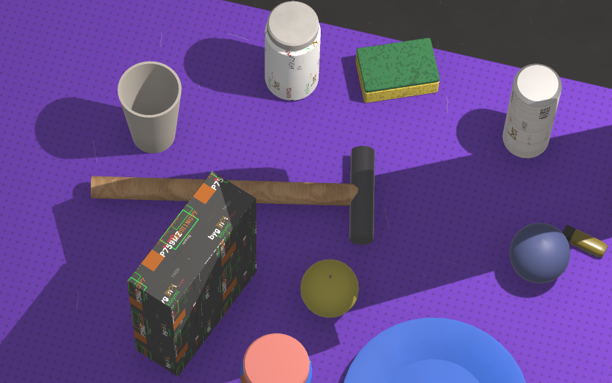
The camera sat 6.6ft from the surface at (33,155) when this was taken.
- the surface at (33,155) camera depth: 6.6ft.
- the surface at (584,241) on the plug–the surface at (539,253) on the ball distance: 0.2ft.
